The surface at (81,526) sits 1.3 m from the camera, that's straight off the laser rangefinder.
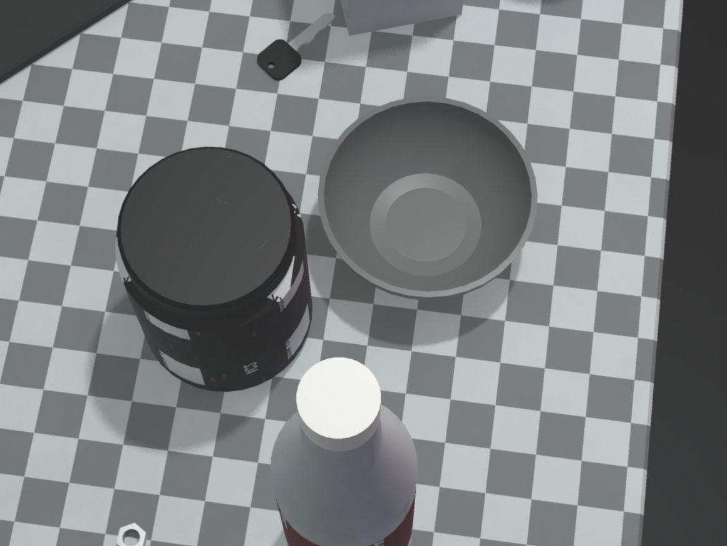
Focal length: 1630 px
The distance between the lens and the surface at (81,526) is 1.3 m.
